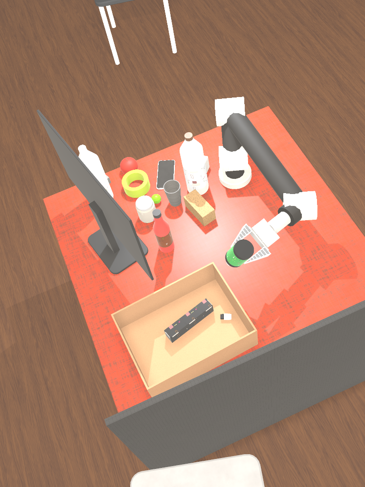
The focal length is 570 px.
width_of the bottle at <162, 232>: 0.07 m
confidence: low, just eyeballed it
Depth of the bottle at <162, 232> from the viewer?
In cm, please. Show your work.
Real size ≈ 5.7 cm
Edge pixels: (154, 233), (169, 228)
Size in the image = √((169 - 154)² + (233 - 228)²) = 16 px
Distance = focal length × real size / size in the image = 570 × 5.7 / 16 = 203.1 cm
